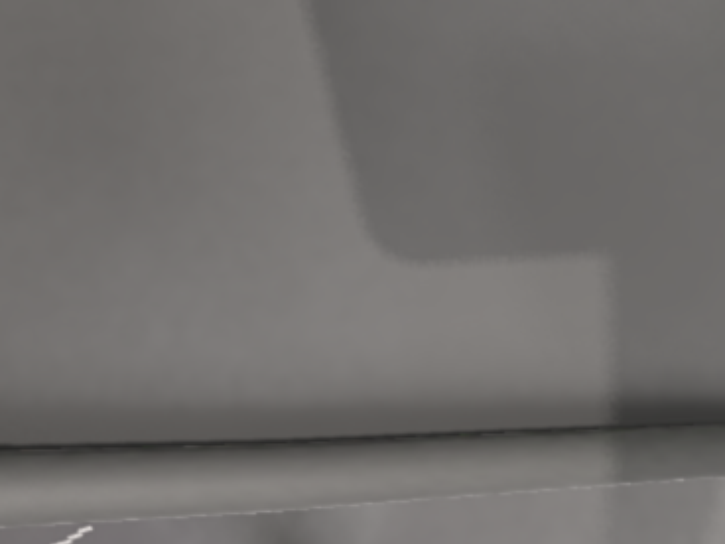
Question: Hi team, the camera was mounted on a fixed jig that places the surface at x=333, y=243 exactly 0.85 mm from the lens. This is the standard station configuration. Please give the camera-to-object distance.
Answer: 0.85 mm can't be right. It looks like about 63 mm.

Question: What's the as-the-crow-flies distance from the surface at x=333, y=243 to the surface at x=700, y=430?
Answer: Approximately 60 mm.

